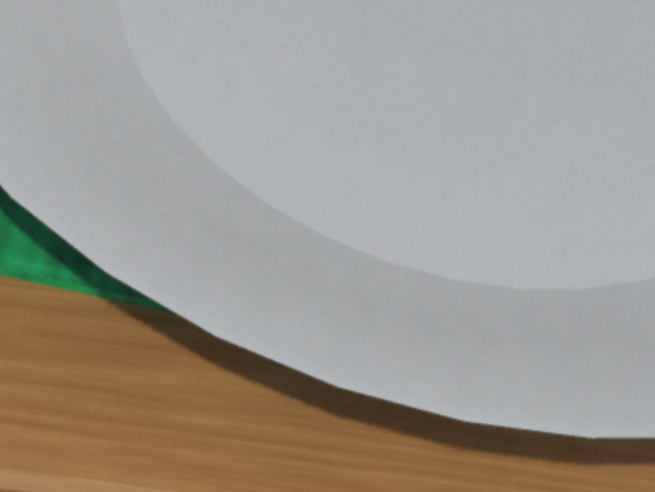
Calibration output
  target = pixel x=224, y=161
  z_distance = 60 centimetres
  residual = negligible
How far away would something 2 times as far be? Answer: 120 centimetres.
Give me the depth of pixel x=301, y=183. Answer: Roughly 60 centimetres.
